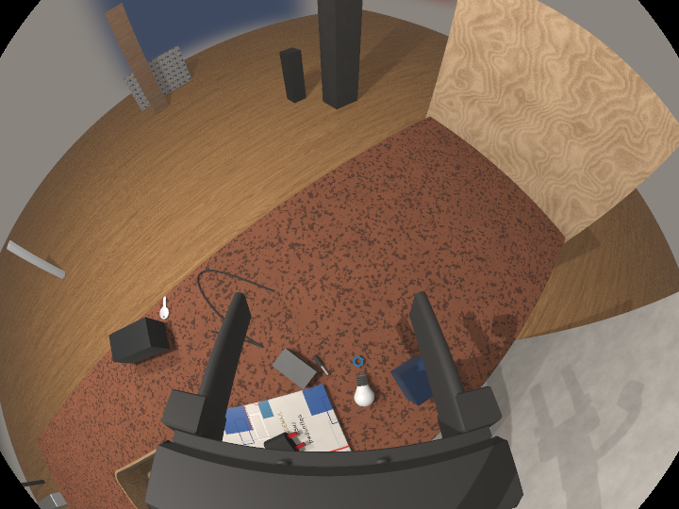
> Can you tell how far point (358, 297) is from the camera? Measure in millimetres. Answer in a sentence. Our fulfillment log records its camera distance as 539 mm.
Relative to the camera, point (358, 297) sits at a depth of 539 millimeters.
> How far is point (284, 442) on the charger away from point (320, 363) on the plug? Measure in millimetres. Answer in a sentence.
From point (284, 442) on the charger to point (320, 363) on the plug it is 188 millimeters.
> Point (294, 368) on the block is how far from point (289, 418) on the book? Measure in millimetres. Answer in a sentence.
The straight-line distance between point (289, 418) on the book and point (294, 368) on the block is 118 millimeters.
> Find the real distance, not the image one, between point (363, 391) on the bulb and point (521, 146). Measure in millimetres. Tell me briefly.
Straight-line distance, point (363, 391) on the bulb to point (521, 146): 830 millimeters.
